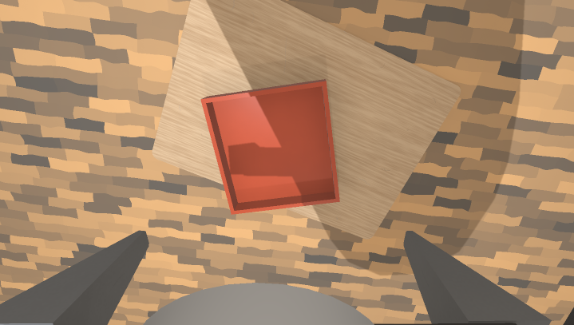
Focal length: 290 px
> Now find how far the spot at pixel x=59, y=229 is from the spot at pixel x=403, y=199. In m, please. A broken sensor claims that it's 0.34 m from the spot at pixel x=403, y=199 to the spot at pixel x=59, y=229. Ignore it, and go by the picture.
Around 0.436 m.
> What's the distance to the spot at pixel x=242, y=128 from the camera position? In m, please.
Around 0.316 m.
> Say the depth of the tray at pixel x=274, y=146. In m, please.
Around 0.321 m.
